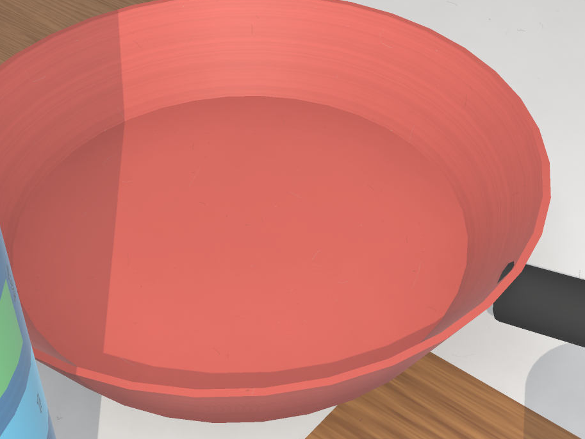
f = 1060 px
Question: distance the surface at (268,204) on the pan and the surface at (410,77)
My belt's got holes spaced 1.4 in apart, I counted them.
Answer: 4 in

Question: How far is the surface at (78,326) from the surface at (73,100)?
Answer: 5 in

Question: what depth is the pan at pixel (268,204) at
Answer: 18 in

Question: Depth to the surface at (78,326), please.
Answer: 16 in

